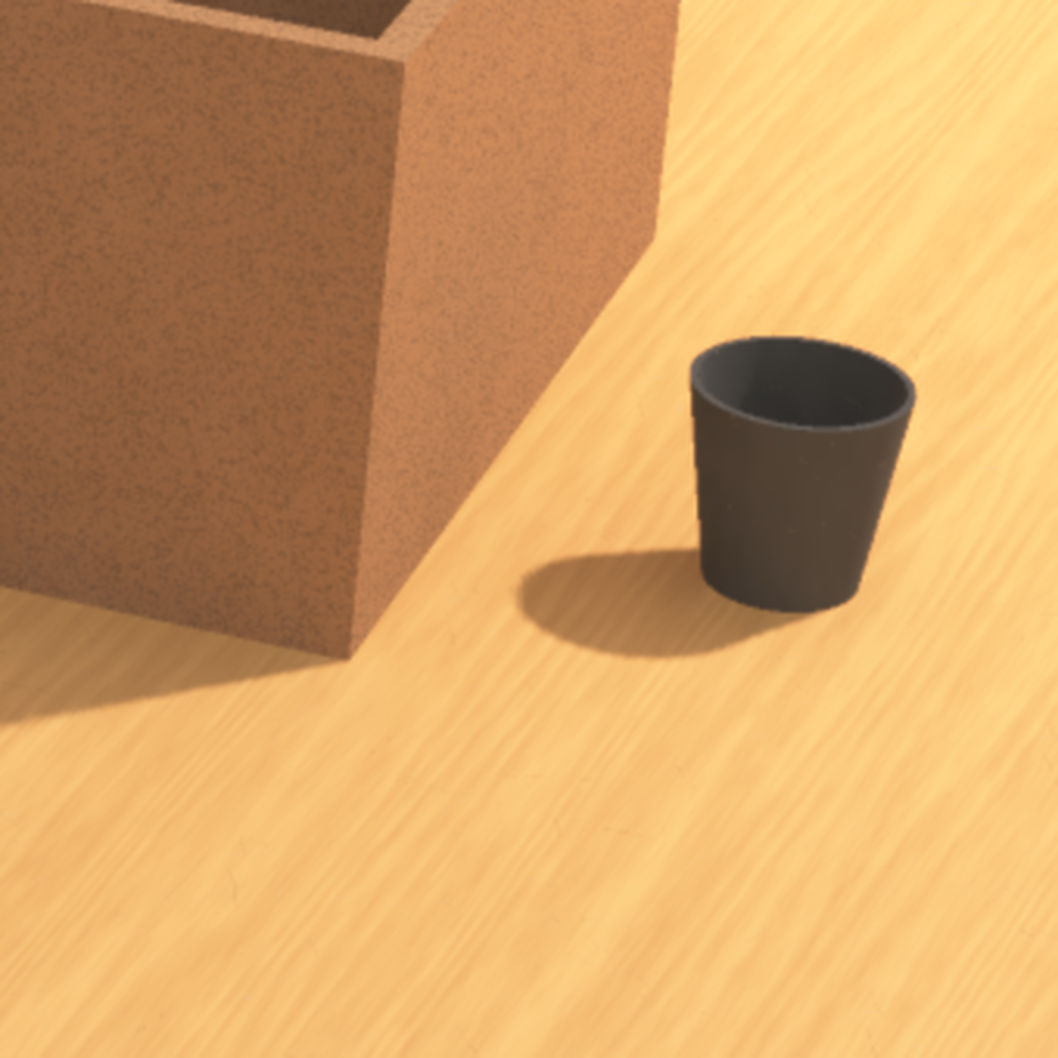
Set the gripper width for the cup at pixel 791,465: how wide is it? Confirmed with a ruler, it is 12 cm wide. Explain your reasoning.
True span = 12.0 cm (from the question)
So the width is 12.0 cm.
